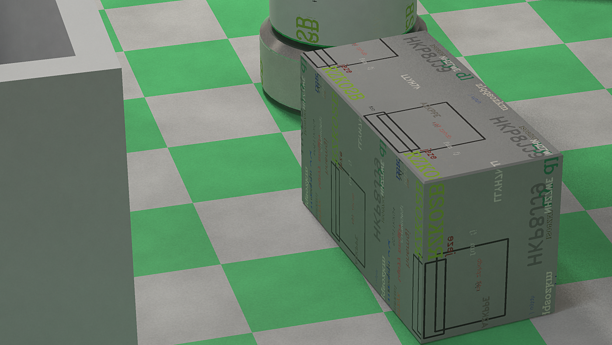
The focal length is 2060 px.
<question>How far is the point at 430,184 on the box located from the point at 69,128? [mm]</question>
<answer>It comes to 176 millimetres.</answer>
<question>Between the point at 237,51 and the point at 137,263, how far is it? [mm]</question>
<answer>I get 220 millimetres.</answer>
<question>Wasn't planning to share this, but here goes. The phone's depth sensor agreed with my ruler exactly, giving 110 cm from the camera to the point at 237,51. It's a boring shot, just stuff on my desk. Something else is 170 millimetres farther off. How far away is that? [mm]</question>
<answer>That comes to 1270 millimetres.</answer>
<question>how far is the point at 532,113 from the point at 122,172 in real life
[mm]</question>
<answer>Straight line: 372 millimetres.</answer>
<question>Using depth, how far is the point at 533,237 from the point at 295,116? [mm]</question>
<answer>217 millimetres</answer>
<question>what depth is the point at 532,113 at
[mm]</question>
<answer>Depth: 1033 millimetres.</answer>
